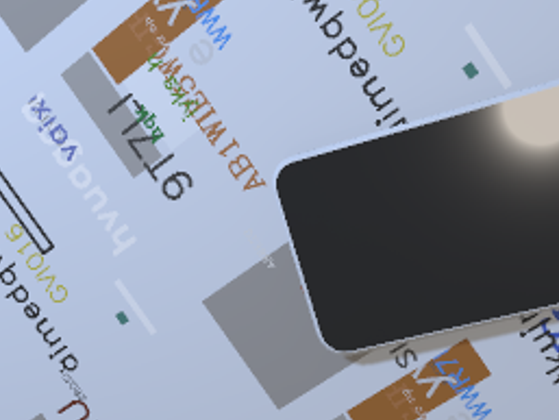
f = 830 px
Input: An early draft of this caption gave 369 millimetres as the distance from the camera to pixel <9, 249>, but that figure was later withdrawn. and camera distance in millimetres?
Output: 332 millimetres
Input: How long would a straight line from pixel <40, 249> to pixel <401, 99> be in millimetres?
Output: 149 millimetres
